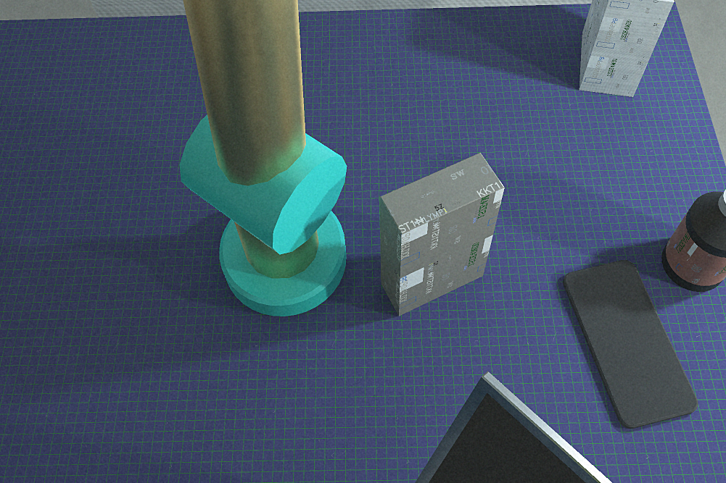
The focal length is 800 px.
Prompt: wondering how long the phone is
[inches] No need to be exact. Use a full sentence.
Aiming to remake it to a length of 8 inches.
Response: The longest visible dimension of the phone is 6 inches.

